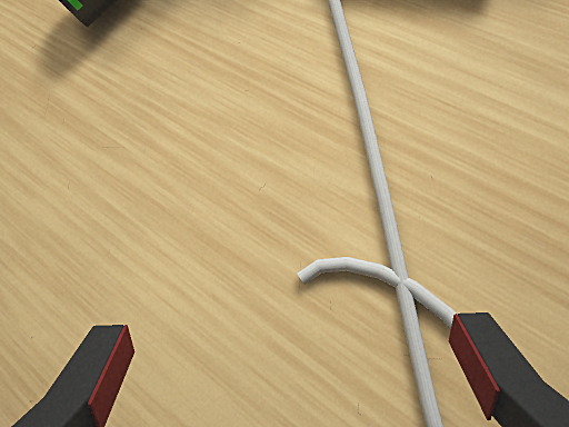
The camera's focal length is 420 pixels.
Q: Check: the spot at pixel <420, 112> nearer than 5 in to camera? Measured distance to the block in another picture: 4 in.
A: no
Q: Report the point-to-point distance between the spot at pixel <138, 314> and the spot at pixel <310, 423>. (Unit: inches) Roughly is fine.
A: Roughly 3 in in a straight line.
